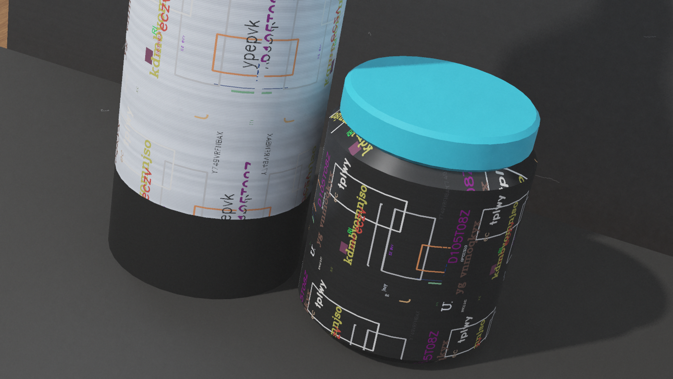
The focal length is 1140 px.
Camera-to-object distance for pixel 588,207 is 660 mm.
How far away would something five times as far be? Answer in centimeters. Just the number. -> 330
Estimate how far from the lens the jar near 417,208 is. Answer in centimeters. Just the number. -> 42.9
